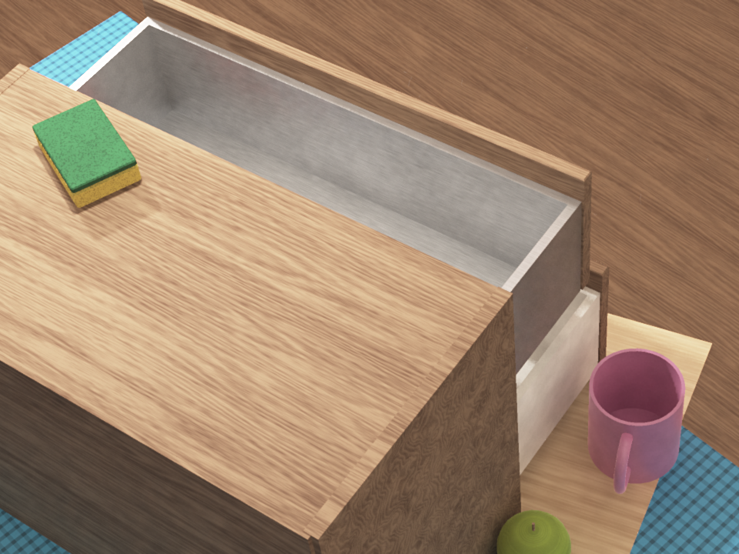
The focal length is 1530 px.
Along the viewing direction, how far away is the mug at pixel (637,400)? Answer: 1.408m
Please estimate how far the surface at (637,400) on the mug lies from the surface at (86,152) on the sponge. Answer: 0.552m
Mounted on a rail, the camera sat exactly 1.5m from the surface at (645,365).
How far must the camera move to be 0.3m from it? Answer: 1.2m
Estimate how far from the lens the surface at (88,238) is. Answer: 1.31m
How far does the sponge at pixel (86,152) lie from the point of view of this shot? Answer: 1.339m
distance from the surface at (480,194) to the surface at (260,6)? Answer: 1.749m
